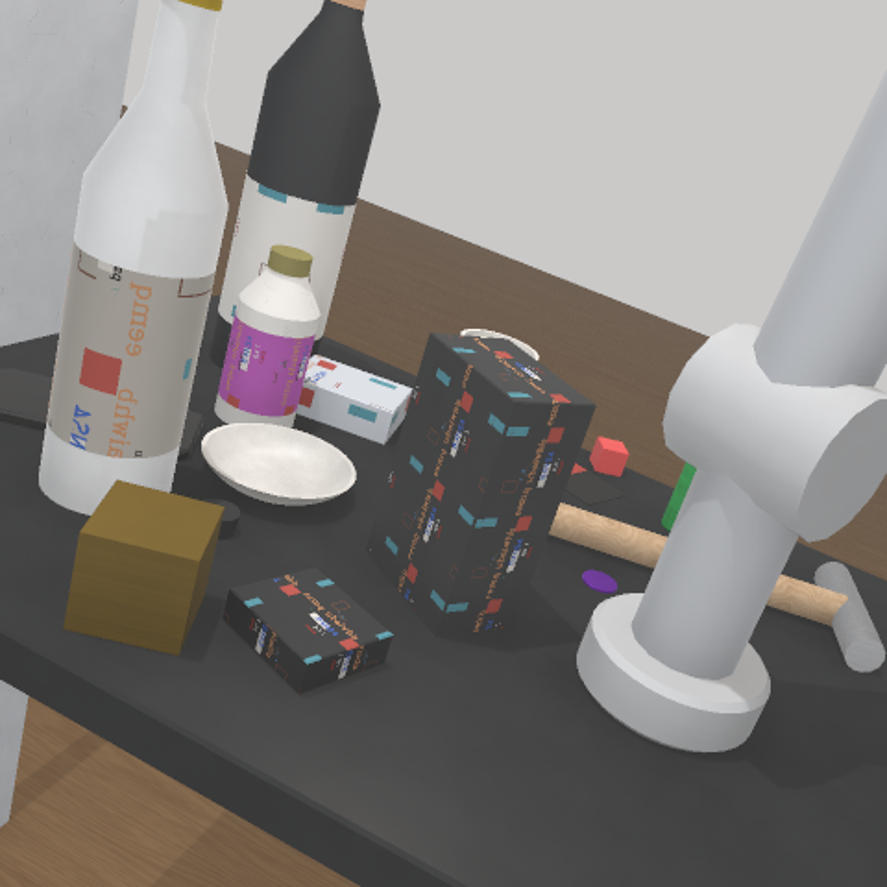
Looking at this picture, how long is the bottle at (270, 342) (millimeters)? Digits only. 128
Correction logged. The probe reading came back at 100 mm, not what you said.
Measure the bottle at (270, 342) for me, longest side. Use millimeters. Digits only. 100
